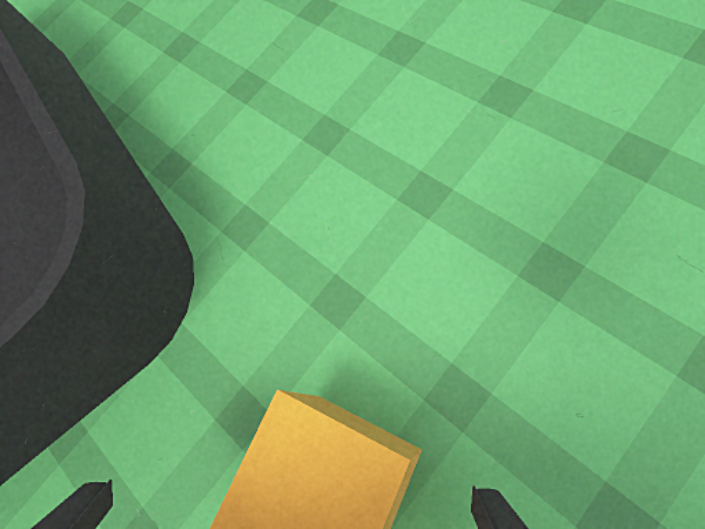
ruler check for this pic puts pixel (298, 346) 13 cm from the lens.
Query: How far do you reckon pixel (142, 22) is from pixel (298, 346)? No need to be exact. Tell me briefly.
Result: 17 cm
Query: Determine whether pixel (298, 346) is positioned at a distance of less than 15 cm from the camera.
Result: yes
